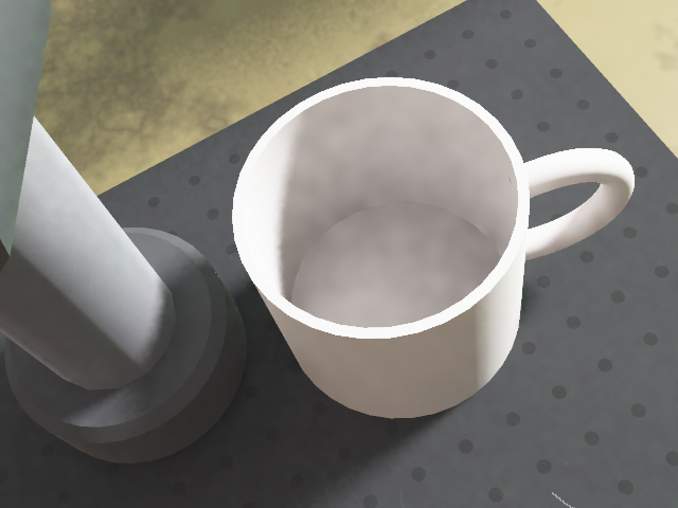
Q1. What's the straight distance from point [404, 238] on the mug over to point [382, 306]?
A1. Approximately 1.1 inches

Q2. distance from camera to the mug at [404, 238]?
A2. Approximately 12.8 inches

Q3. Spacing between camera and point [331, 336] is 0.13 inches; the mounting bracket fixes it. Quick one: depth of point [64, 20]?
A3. Approximately 15.9 inches

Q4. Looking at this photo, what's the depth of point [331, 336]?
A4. About 9.4 inches, going by the photo. Is 0.13 inches a typo?

